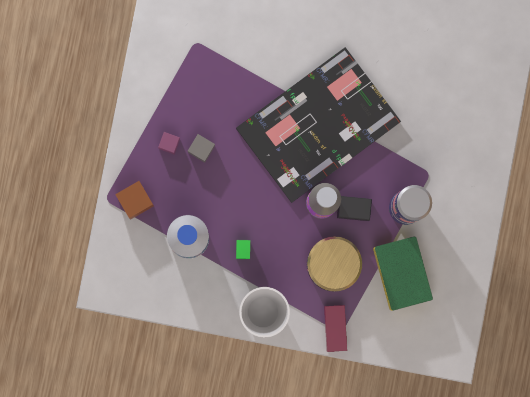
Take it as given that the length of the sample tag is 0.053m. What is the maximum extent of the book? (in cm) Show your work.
Depth ≈ 272.4 cm
Edge pixels: (263, 165), (372, 84)
Apparent size = √((372 - 263)² + (165 - 84)²) = 136 px
Focal length ≈ 1740 px
Real size = depth × apparent size / focal length = 272.4 × 136 / 1740 = 21.3 cm
